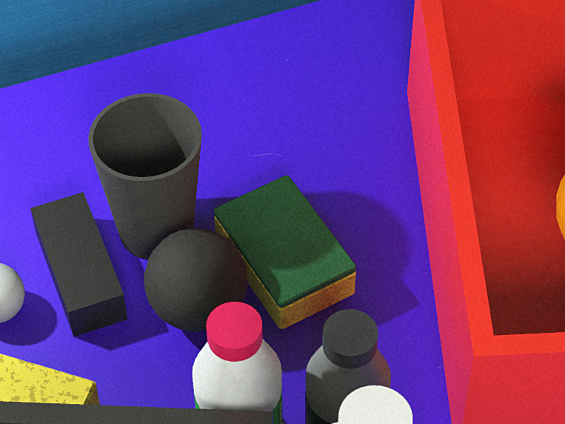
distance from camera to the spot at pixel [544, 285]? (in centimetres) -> 105.6 centimetres
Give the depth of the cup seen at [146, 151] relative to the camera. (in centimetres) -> 106.4 centimetres
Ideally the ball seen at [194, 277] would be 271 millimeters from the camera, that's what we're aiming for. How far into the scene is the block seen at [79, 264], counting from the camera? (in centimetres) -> 103.7 centimetres
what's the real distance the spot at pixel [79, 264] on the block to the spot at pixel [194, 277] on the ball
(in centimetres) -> 9.1 centimetres
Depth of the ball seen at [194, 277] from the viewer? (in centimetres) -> 99.1 centimetres
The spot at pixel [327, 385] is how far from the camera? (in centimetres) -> 87.8 centimetres
